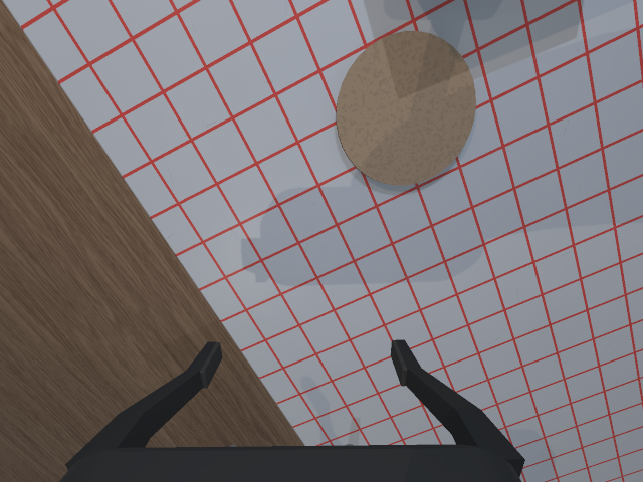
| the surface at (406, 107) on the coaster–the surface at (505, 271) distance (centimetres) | 15 |
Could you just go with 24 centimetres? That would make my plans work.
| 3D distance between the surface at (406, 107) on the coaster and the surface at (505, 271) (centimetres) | 15 |
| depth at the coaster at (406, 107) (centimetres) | 17 |
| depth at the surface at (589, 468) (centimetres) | 27 |
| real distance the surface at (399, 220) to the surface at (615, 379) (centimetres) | 26 |
